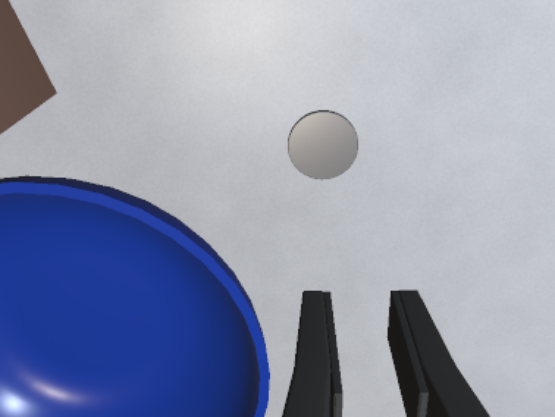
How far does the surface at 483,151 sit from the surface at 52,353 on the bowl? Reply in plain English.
Estimated: 16.3 cm.
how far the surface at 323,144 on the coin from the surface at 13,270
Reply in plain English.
Roughly 11 cm in a straight line.
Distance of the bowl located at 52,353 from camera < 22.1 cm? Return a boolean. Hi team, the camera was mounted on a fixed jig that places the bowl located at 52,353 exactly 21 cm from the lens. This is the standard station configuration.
true
